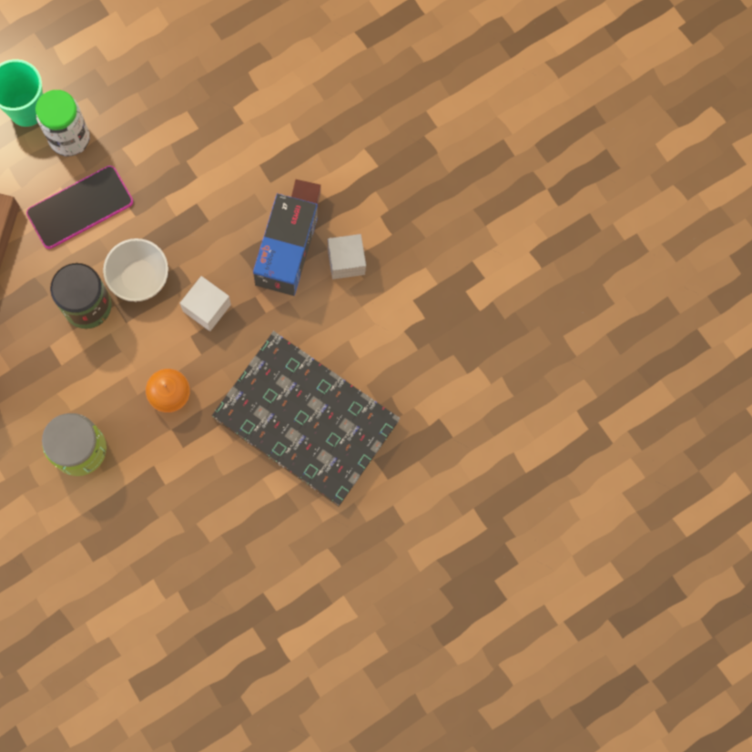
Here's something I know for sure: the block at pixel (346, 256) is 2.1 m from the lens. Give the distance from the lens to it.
2.1 m

